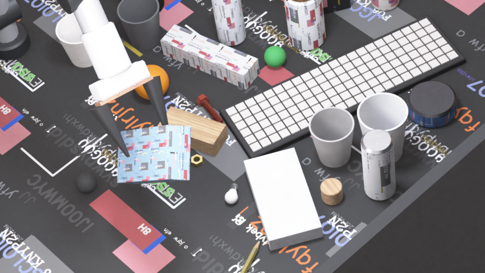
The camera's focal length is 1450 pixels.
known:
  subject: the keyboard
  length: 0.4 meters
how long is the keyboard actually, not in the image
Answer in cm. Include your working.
Real span ≈ 40.0 cm (your figure)
So the length is 40.0 cm.
